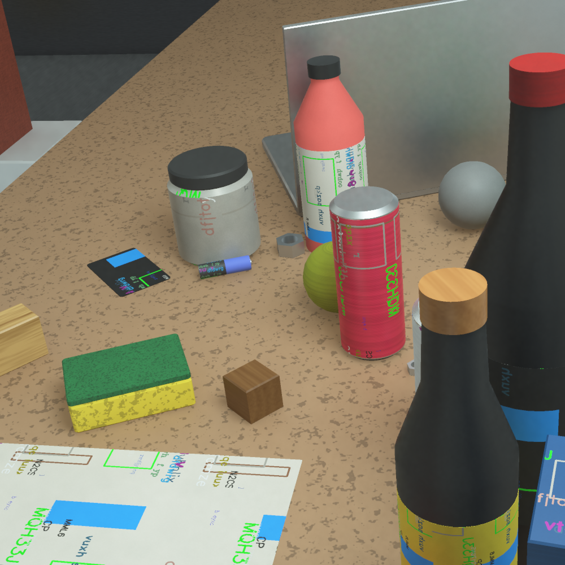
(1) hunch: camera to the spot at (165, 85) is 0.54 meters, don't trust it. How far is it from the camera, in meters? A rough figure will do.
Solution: 1.48
